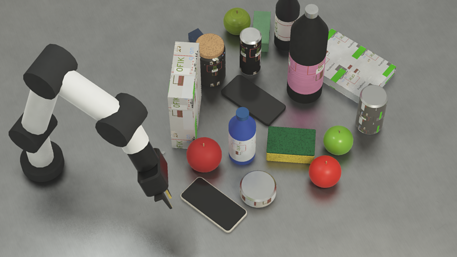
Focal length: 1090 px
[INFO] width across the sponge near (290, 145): 0.11m
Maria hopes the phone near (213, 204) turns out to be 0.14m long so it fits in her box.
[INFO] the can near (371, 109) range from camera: 2.55m
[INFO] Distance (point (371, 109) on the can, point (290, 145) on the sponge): 0.21m
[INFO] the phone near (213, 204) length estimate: 0.15m
